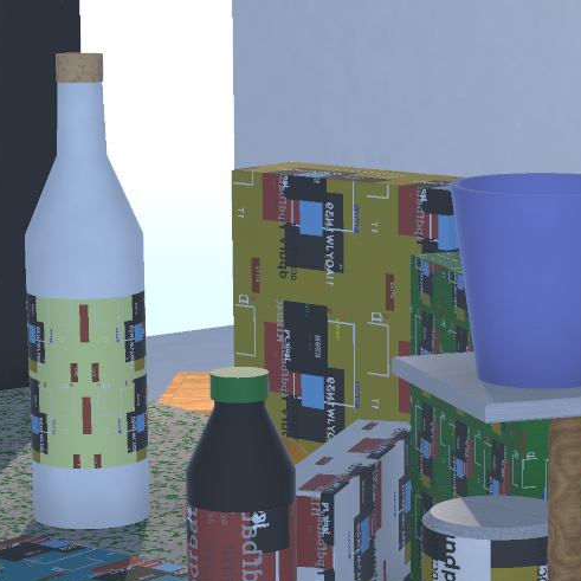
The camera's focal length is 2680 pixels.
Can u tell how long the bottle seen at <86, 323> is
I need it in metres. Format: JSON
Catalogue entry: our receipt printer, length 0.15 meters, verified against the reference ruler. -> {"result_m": 0.3}
